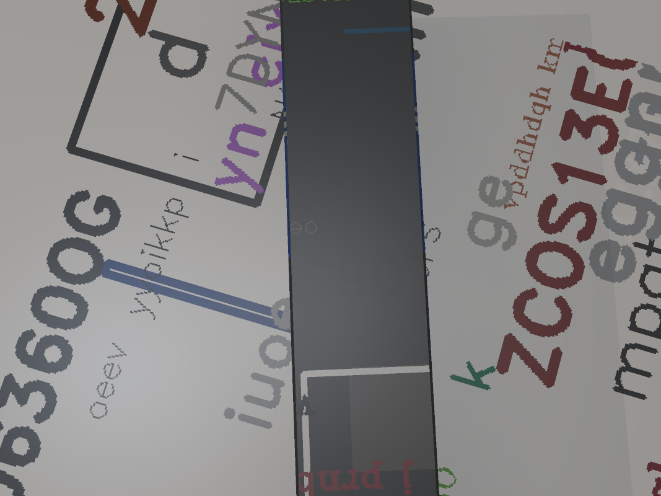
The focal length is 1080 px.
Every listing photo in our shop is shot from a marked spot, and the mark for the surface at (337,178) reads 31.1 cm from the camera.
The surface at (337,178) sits 31.1 cm from the camera.
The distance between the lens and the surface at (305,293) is 30.5 cm.
